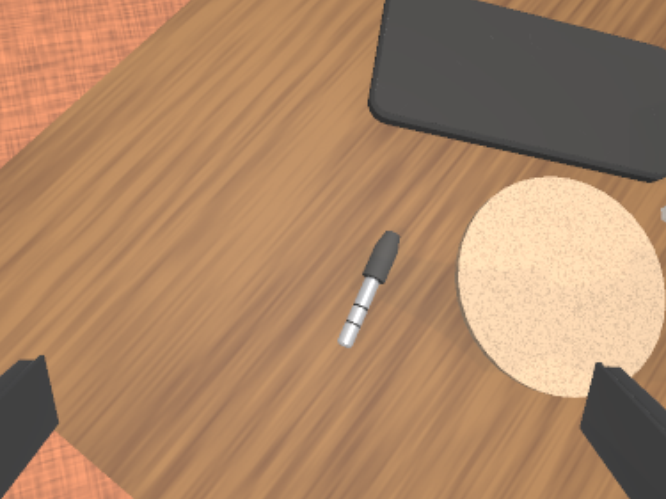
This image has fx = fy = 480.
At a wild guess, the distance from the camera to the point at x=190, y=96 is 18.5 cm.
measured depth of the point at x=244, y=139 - 20.8 cm
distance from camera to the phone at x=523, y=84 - 22.4 cm
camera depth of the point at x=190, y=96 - 20.9 cm
